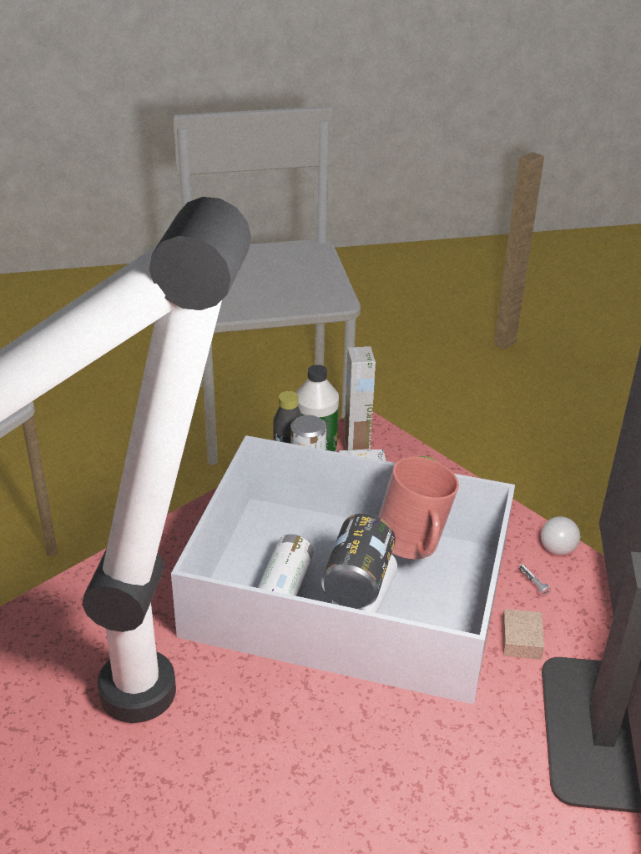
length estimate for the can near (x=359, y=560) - 0.13 metres
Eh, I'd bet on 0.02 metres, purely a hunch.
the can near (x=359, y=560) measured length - 0.13 metres
